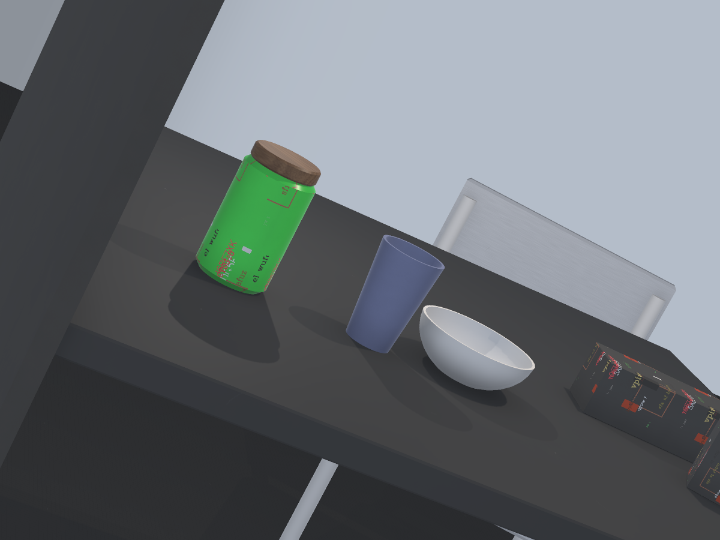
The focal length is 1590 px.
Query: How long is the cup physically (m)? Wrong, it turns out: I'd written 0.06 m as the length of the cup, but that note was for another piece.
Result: 0.12 m
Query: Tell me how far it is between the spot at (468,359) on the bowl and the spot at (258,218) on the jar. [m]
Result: 0.26 m
